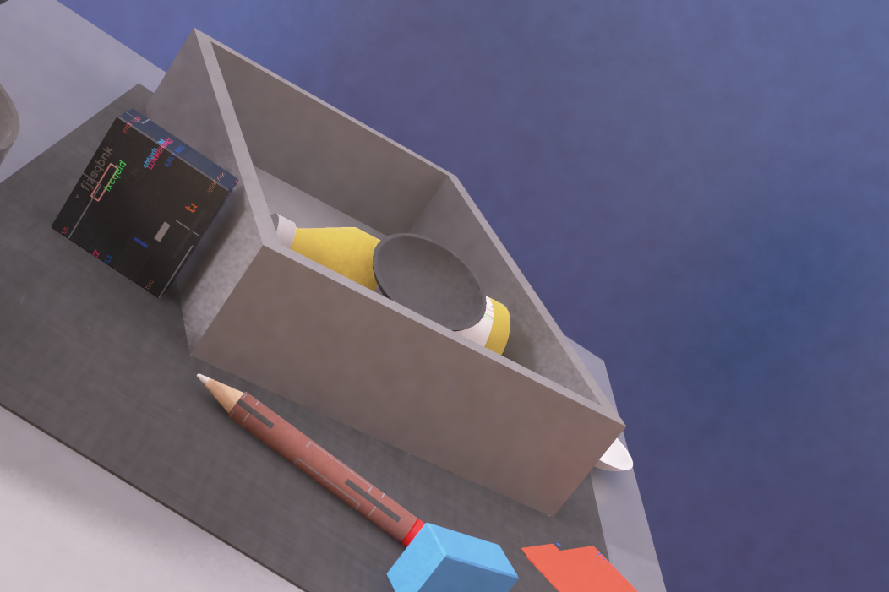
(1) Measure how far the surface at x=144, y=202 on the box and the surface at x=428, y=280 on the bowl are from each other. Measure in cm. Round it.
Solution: 21 cm
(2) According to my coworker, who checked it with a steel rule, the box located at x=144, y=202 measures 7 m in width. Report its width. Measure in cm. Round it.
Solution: Roughly 7 cm. The 7 m figure must have the wrong number or unit.
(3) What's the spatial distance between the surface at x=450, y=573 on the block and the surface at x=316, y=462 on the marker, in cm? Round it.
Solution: 9 cm
